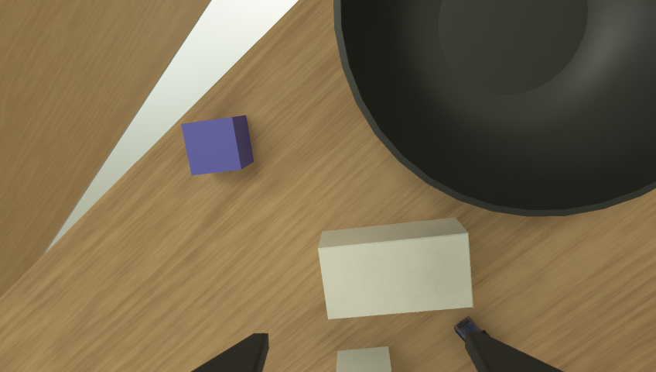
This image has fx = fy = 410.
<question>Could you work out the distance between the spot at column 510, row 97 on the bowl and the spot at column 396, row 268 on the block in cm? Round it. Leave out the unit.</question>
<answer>11</answer>
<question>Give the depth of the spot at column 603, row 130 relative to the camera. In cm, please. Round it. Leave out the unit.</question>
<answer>20</answer>
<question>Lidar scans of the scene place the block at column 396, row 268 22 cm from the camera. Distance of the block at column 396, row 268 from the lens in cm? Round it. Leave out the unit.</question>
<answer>22</answer>
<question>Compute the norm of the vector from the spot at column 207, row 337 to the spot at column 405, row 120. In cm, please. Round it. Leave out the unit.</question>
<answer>19</answer>
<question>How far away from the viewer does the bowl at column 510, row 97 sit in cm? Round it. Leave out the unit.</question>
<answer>22</answer>
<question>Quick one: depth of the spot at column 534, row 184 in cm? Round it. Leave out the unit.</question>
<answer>20</answer>
